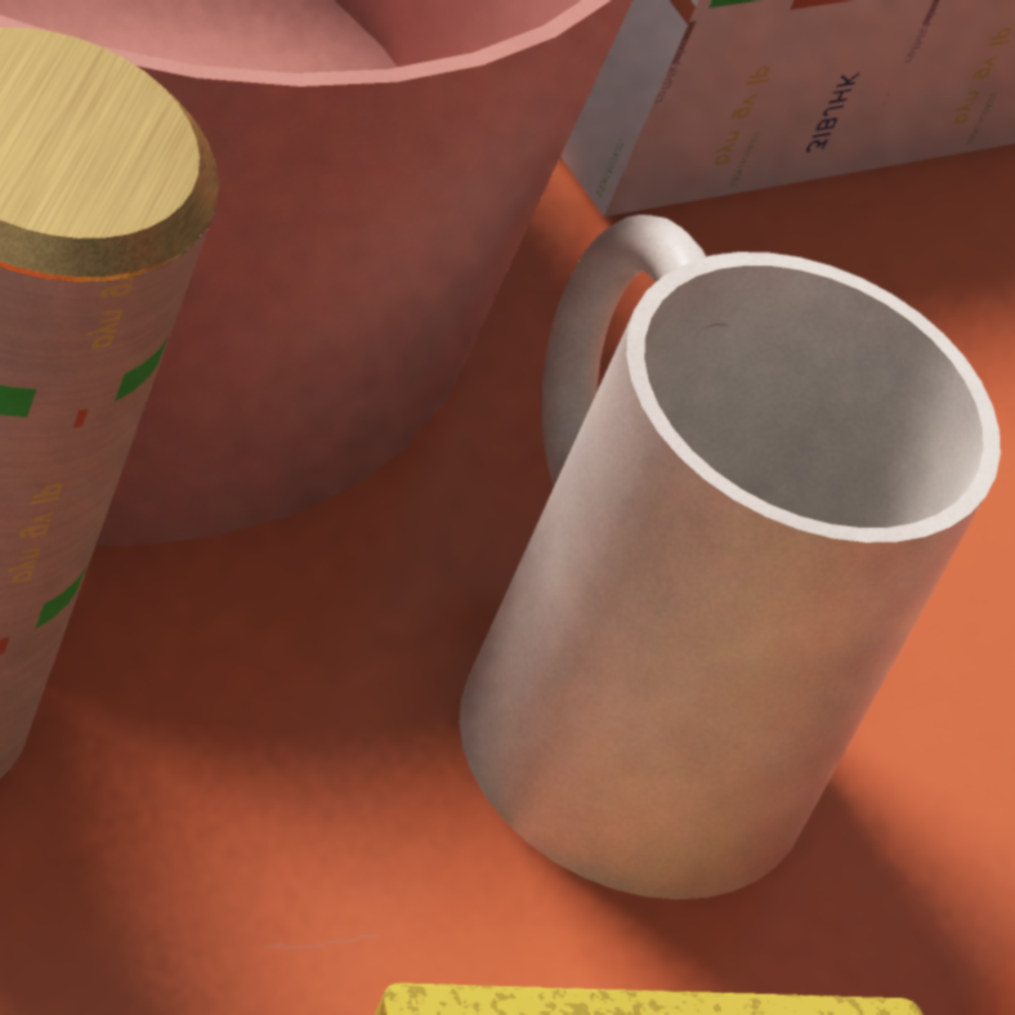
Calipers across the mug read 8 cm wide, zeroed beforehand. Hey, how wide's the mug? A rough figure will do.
8 cm wide.
